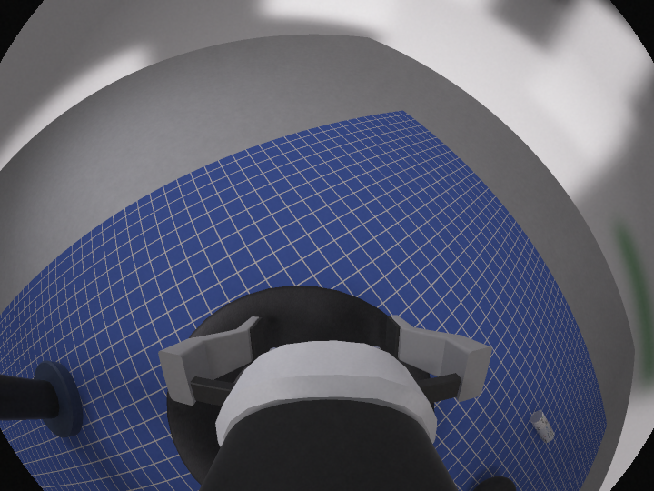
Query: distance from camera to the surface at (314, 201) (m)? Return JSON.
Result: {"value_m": 0.265}
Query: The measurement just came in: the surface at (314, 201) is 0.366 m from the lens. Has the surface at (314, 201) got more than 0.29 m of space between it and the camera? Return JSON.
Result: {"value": true}
